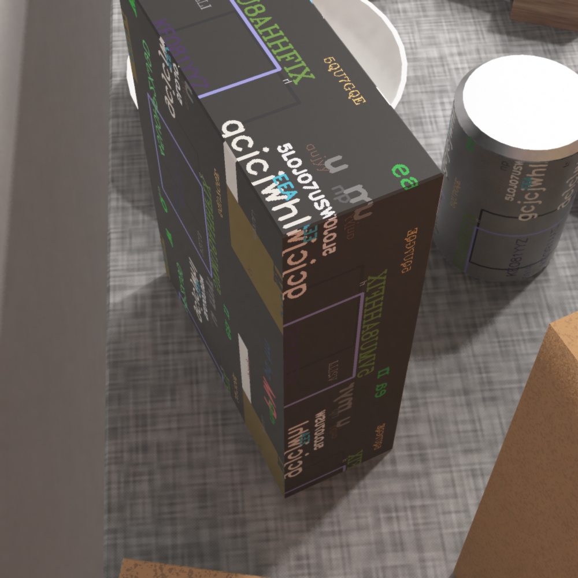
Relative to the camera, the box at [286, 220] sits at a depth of 13.2 inches.
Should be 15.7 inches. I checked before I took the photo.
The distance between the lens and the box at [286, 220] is 15.7 inches.
